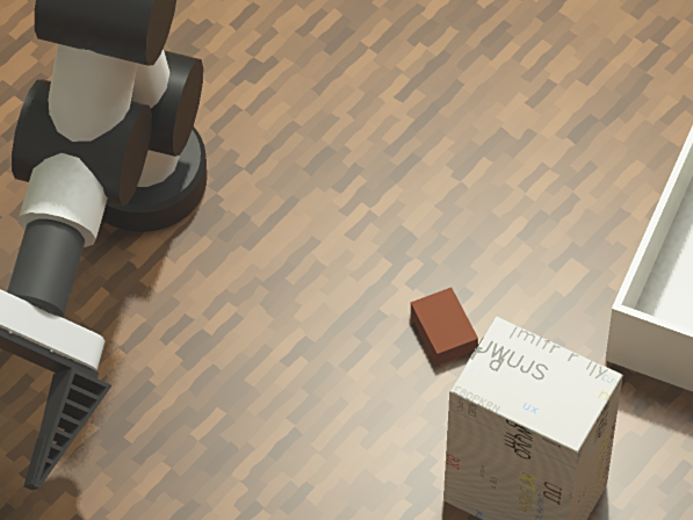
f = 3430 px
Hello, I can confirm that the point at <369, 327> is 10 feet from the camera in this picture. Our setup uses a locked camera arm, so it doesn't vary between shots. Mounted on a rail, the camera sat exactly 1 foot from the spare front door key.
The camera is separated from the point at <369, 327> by 10 feet.
